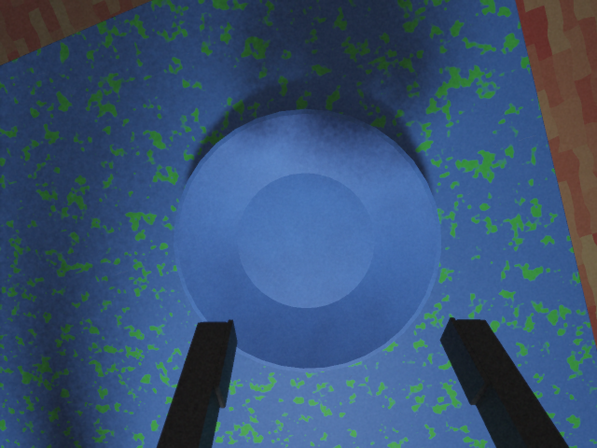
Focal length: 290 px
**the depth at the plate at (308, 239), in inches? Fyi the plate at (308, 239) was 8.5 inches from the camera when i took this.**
8.5

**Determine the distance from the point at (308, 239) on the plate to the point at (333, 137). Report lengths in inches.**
3

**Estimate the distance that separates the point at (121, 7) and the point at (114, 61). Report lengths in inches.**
45.4

